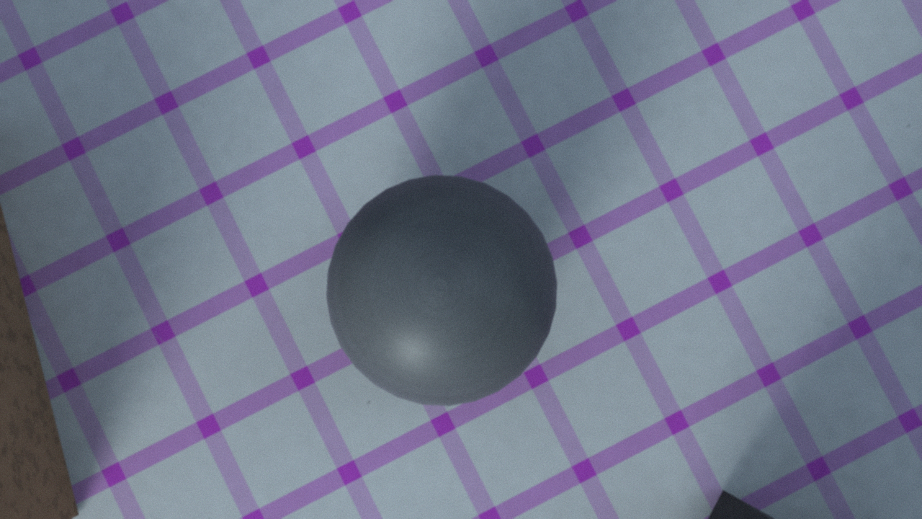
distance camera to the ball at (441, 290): 20 cm
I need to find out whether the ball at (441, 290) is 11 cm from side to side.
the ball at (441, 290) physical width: 5 cm
